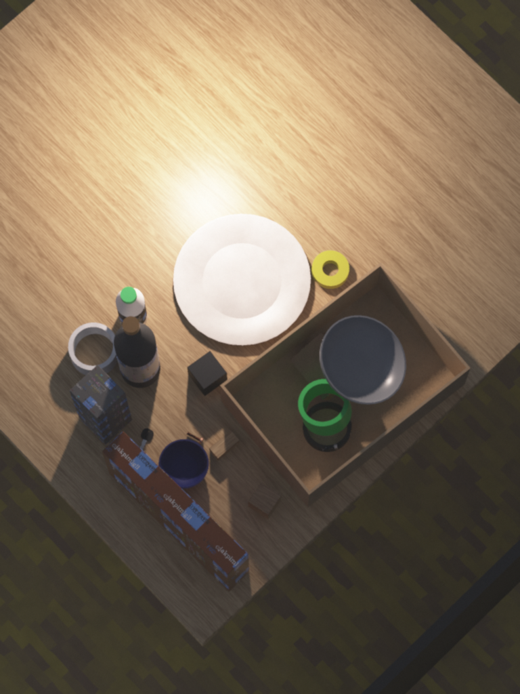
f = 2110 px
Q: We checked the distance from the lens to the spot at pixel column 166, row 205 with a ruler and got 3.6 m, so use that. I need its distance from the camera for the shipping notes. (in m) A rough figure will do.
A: The camera is 3.6 m from the spot at pixel column 166, row 205.
